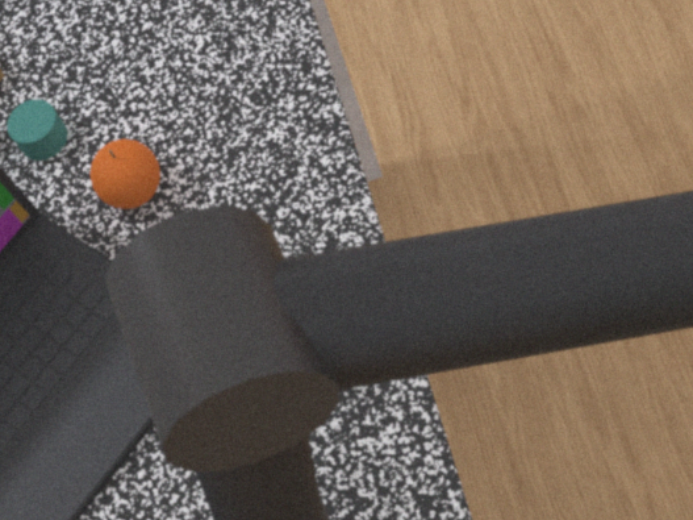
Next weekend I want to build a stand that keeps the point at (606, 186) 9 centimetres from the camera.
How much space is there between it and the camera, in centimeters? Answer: 183 centimetres
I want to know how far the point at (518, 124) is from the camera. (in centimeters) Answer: 190 centimetres
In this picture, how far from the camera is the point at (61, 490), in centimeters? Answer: 107 centimetres
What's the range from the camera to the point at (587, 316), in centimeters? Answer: 61 centimetres
